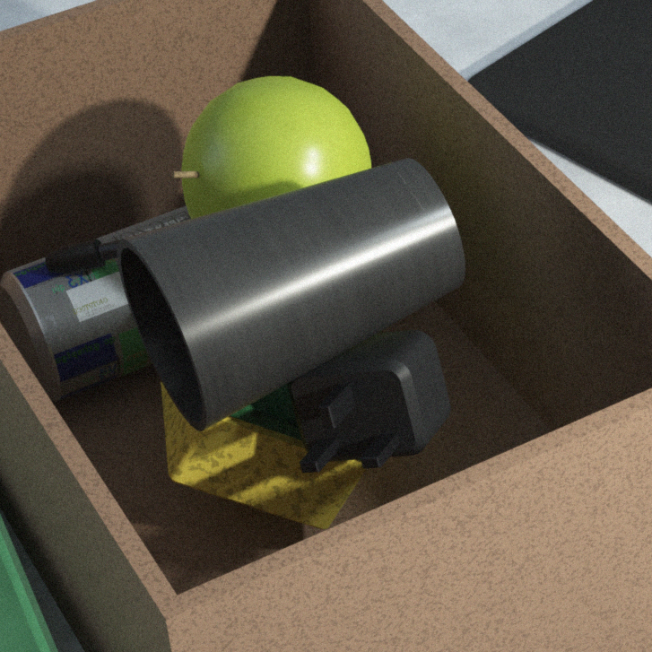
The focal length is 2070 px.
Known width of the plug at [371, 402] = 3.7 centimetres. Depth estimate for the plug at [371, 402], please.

49.7 centimetres

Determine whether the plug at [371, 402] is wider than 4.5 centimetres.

No

